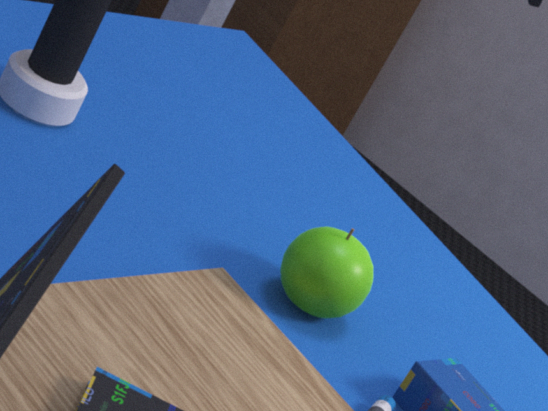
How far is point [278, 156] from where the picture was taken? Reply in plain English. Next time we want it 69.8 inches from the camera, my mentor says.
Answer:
Depth: 58.8 inches.
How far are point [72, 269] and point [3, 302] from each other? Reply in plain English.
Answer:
About 16.4 inches, straight-line.
